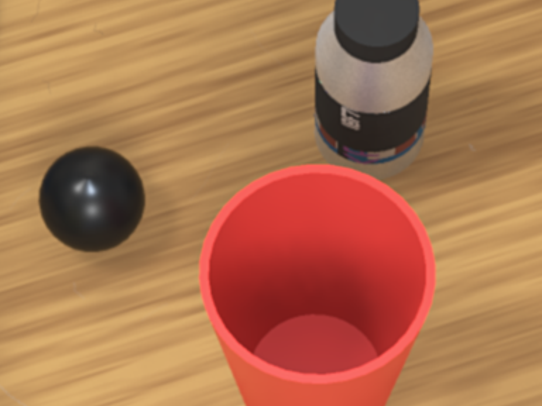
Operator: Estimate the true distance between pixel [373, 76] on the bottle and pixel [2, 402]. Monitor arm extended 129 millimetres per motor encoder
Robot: 184 millimetres
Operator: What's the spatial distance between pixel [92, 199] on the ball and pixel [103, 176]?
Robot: 9 millimetres
